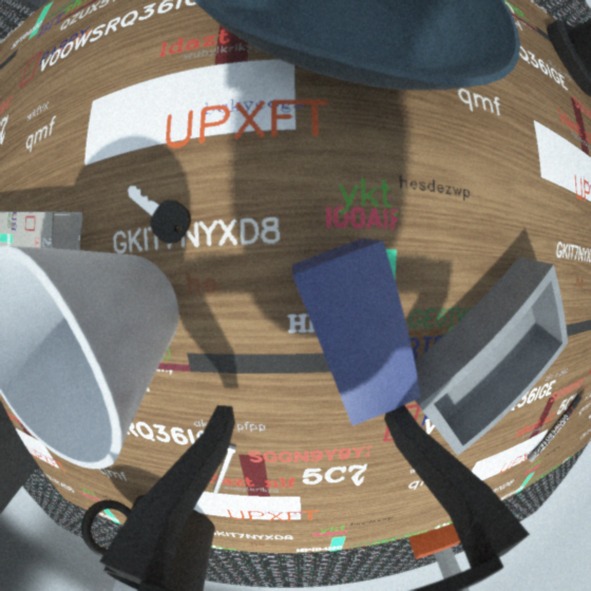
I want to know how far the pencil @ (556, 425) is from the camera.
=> About 6.5 inches.
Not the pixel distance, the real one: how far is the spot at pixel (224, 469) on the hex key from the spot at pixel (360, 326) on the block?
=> About 5.6 inches.
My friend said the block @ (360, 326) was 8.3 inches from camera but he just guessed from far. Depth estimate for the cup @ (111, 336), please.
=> About 2.3 inches.
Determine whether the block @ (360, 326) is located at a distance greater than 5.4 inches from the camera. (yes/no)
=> No.
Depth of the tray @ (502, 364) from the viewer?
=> About 5.4 inches.
